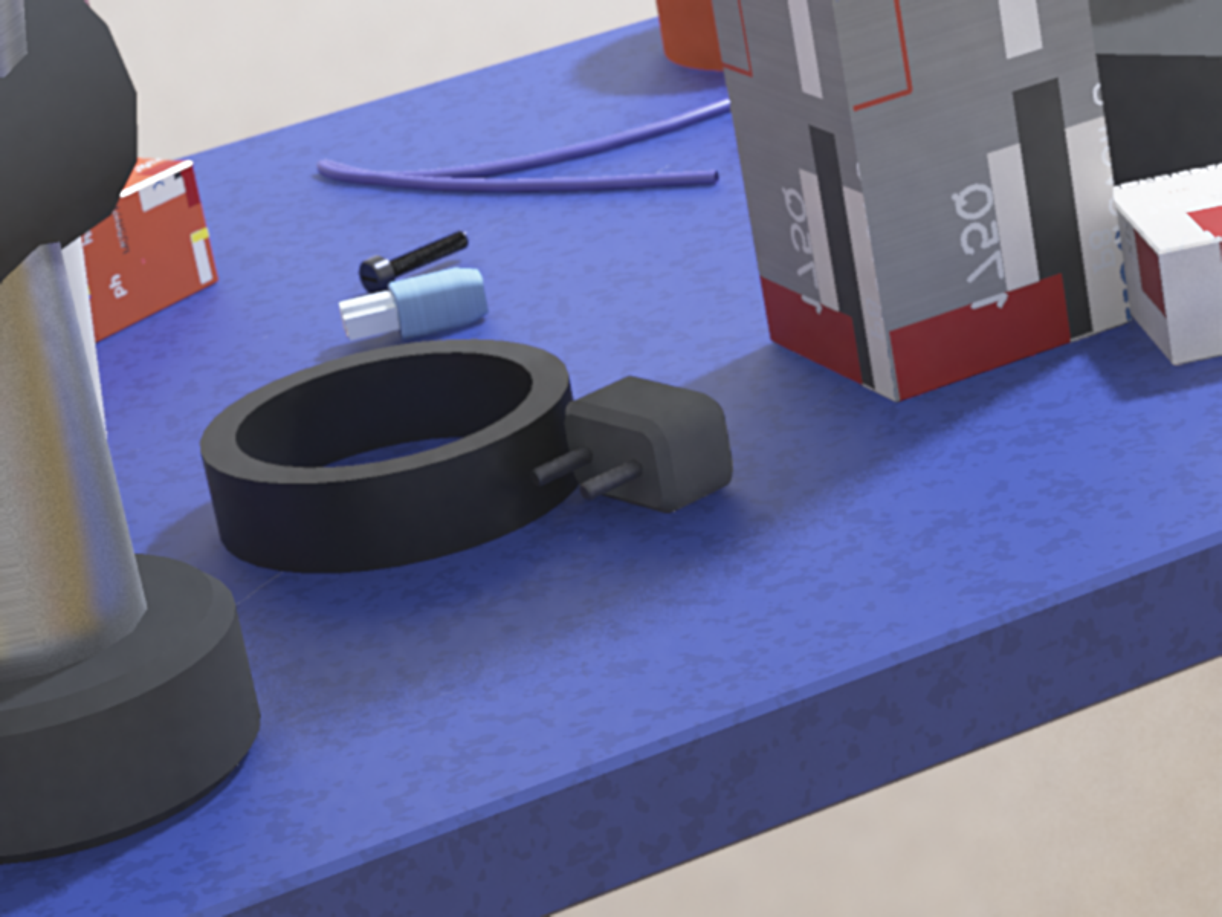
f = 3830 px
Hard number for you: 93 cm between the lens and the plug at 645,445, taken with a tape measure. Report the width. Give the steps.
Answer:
Depth = 93.0 cm (given)
Opposite edges: (566, 427), (731, 464)
Apparent span = √((731 - 566)² + (464 - 427)²) = 169 px
Physical span = depth × apparent span / focal length = 93.0 × 169 / 3830 = 4.1 cm
